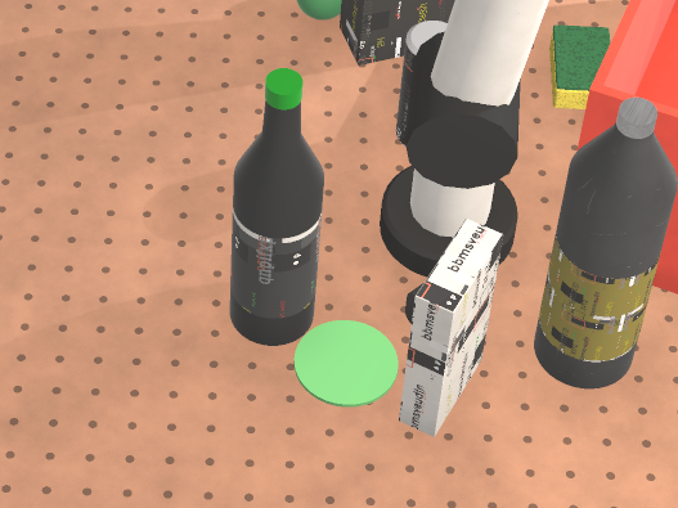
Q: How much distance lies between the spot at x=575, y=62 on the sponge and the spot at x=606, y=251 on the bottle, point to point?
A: About 0.4 m.
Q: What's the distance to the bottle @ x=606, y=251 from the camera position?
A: About 1.75 m.
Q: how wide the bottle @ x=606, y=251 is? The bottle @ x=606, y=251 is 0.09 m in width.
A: 0.09 m.
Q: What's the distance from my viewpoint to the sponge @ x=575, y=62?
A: About 2.21 m.
